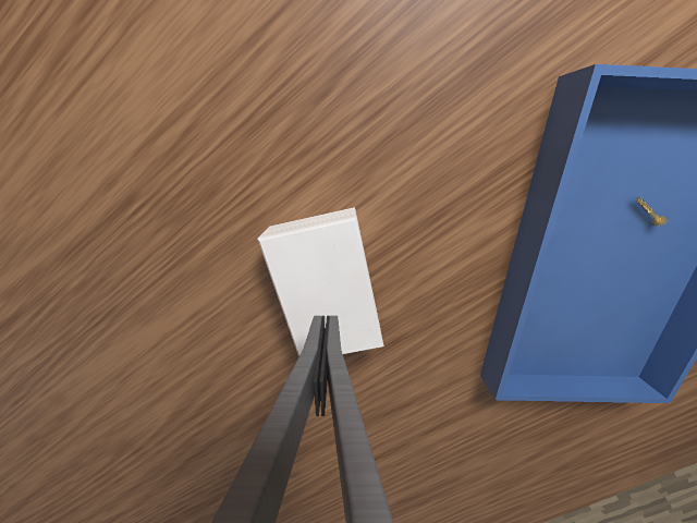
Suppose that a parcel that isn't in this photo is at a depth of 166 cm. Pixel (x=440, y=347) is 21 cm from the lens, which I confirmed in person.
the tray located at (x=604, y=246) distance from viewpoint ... 18 cm
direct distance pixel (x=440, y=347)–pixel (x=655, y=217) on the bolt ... 15 cm
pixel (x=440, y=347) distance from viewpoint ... 21 cm
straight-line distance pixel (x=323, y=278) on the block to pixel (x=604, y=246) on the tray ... 18 cm
